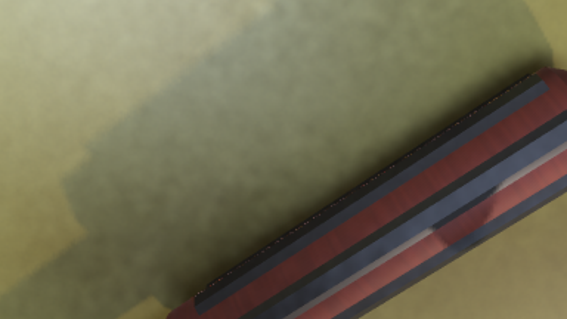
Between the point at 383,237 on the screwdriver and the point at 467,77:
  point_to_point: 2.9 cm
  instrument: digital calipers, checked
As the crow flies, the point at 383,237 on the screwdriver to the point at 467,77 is 2.9 cm.
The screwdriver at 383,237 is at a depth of 10.3 cm.
